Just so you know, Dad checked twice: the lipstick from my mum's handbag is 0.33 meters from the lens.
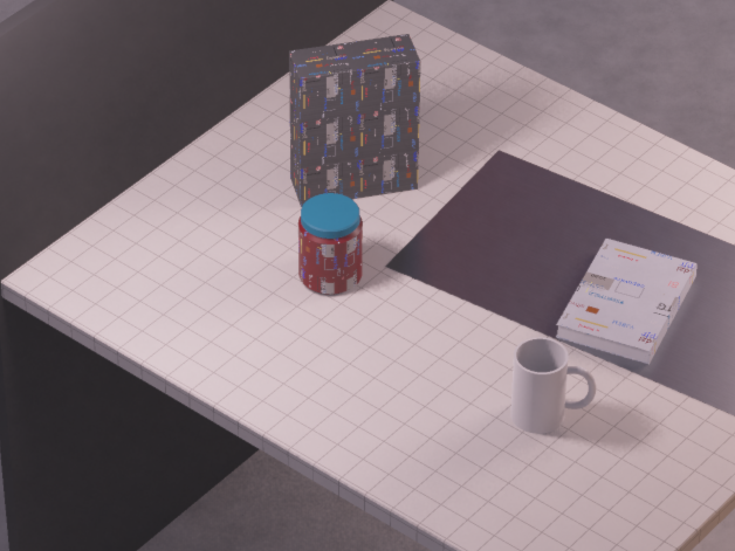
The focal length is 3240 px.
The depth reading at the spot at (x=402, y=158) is 4.29 meters.
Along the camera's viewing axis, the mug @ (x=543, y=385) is 3.93 meters out.
